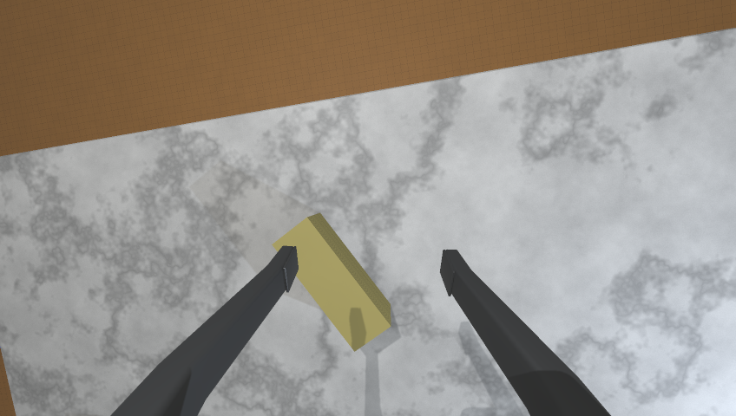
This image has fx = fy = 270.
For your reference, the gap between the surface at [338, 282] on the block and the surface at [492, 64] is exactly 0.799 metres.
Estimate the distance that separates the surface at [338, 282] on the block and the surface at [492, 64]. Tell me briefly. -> Straight line: 0.799 metres.
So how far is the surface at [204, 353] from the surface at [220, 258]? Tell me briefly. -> 0.202 metres
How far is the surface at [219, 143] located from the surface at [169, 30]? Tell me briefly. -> 0.871 metres
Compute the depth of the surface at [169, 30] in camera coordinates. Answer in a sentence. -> It's 0.803 metres away.
